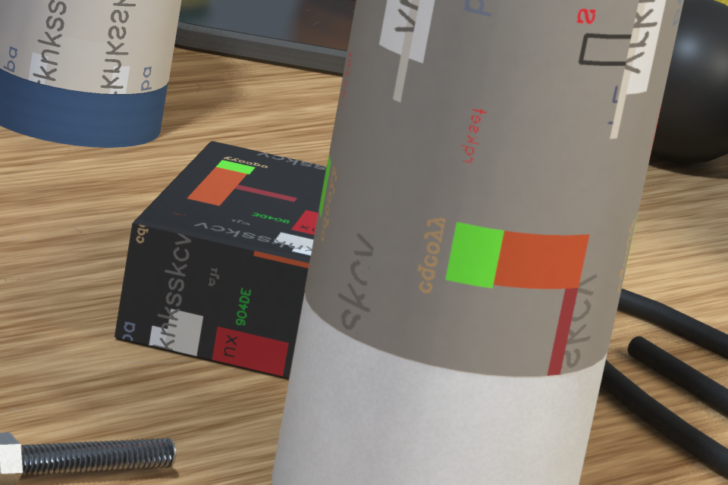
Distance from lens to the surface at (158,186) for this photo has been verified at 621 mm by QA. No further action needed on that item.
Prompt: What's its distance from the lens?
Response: 621 mm

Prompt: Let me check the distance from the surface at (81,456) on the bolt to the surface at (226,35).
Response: around 285 mm

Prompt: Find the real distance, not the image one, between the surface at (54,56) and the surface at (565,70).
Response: around 225 mm

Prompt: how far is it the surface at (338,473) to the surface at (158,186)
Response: around 176 mm

